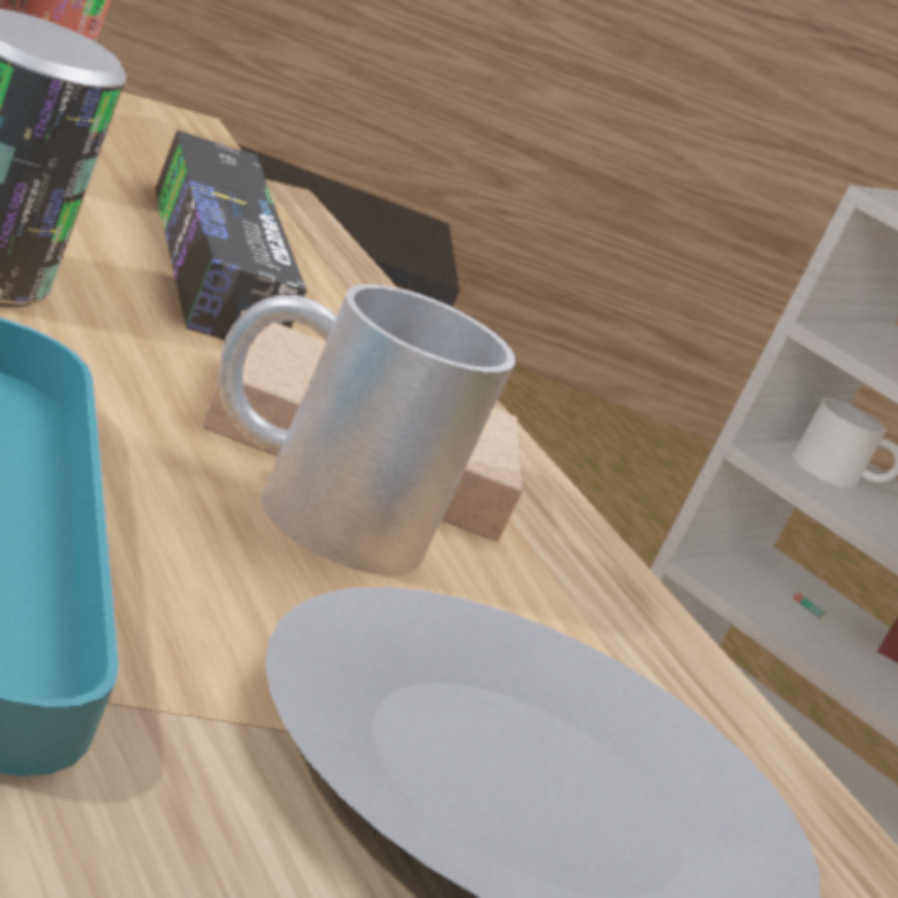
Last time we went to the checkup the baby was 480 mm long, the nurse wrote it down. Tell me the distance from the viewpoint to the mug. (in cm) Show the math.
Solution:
True span ≈ 10.4 cm
Endpoints: (220, 355), (465, 469)
Span in the image = sqrt((465 - 220)^2 + (469 - 355)^2) = 270 px
Focal length ≈ 1970 px
Distance from the camera = focal length * true span / span in the image = 1970 * 10.4 / 270 = 75.9 cm
